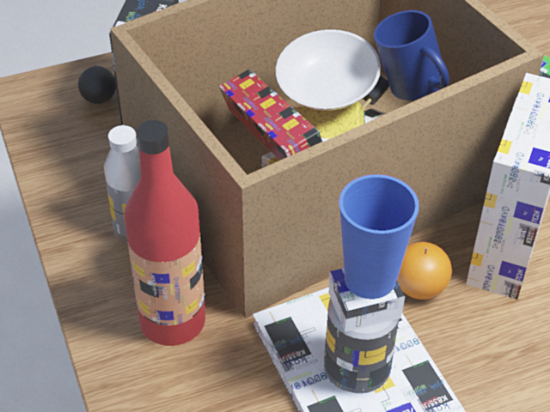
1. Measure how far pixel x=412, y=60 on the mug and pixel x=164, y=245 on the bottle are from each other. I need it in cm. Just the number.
37
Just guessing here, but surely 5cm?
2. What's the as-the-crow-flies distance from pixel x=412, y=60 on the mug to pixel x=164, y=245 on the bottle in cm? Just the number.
37
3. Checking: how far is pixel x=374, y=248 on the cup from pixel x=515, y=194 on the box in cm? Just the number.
24
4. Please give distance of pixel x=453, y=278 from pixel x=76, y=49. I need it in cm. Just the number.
157
